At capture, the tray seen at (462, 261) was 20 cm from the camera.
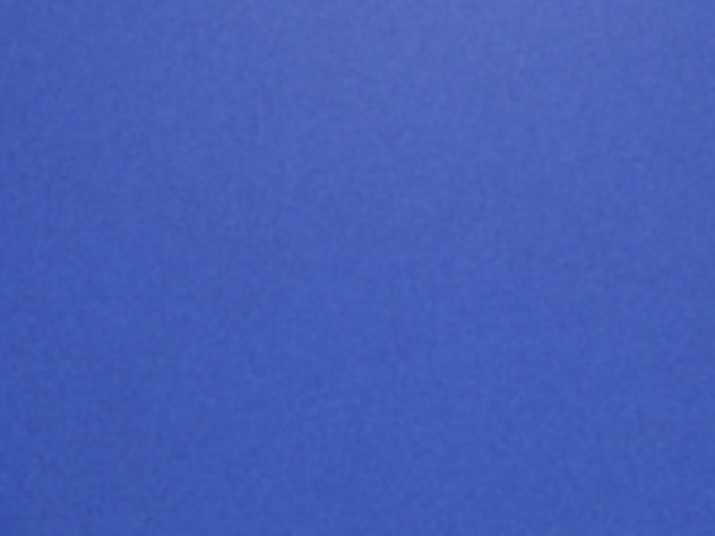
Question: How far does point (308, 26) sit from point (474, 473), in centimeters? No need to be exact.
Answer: 10

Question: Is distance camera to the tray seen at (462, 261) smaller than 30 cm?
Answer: Yes.

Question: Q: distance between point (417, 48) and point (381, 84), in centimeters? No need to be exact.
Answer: 1

